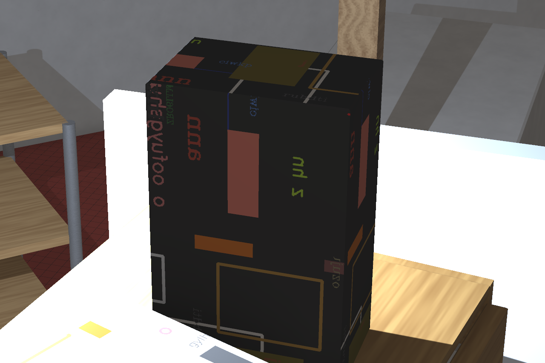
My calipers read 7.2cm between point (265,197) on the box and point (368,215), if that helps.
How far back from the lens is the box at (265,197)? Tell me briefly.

Depth: 69.2cm.

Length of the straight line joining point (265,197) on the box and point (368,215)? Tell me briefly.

Straight line: 7.2cm.

